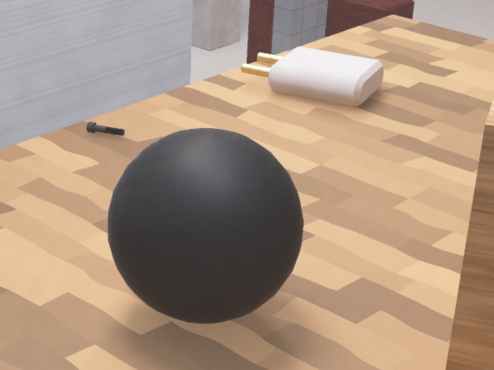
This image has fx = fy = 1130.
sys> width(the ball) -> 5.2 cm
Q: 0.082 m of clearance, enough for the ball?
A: Yes.
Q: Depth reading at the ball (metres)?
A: 0.285 m.
